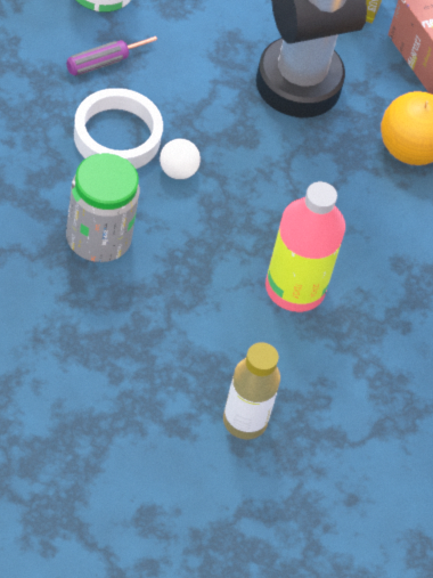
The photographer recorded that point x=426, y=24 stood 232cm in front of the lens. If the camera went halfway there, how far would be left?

116cm

